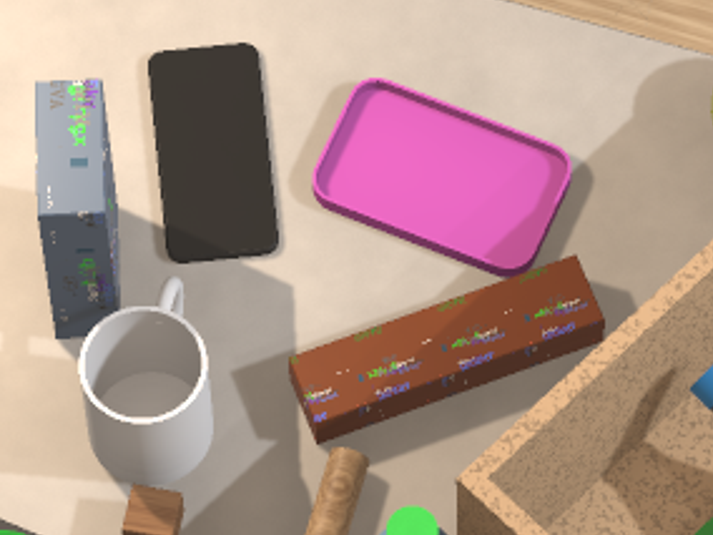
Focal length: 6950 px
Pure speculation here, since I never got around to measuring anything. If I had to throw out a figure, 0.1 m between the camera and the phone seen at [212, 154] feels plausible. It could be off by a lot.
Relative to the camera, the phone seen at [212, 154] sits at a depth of 4.29 m.
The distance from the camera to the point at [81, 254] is 4.14 m.
